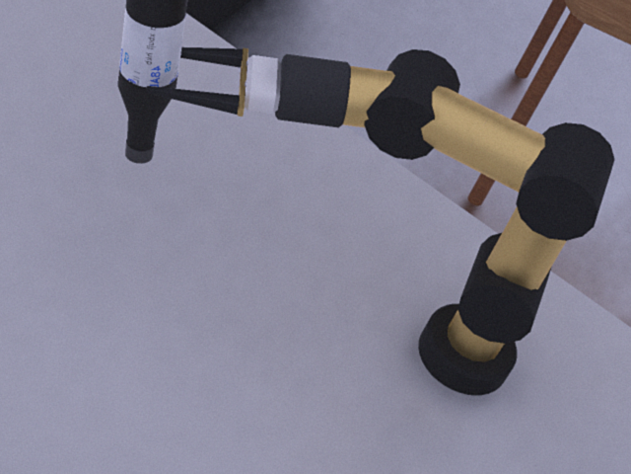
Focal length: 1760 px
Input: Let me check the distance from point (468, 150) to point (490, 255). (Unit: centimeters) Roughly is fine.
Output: 12 cm
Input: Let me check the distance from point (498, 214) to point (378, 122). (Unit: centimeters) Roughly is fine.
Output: 125 cm
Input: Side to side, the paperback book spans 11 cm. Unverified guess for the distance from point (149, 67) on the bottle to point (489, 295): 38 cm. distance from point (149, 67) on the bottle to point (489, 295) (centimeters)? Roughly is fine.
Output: 41 cm
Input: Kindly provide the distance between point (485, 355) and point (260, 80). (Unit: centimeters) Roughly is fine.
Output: 38 cm
